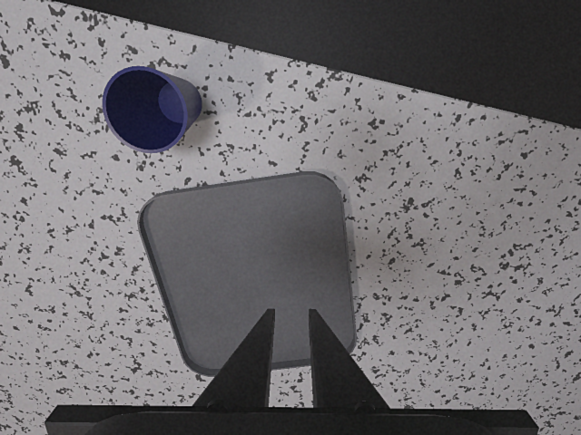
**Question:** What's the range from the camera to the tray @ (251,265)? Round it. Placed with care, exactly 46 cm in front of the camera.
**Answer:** 46 cm

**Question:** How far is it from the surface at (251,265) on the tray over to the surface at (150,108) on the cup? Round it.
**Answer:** 22 cm

